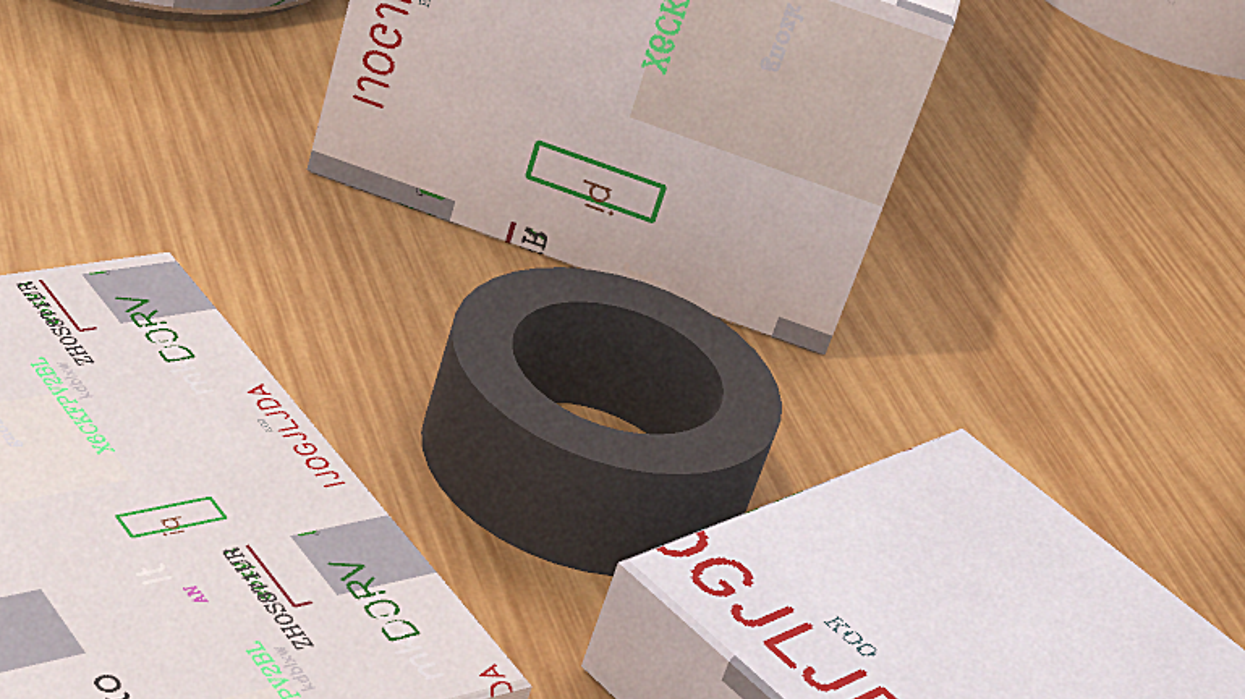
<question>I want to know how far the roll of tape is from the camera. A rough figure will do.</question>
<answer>about 43cm</answer>
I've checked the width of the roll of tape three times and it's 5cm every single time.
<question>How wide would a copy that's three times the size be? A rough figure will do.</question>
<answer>15cm</answer>
